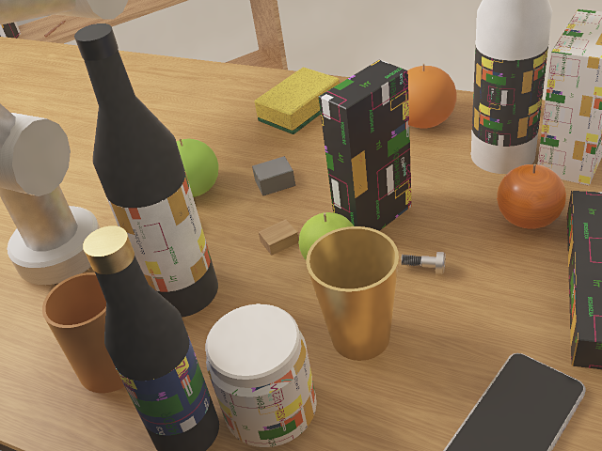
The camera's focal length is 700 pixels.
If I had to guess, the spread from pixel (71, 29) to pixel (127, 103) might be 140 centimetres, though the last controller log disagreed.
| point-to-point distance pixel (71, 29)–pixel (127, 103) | 126.8 centimetres |
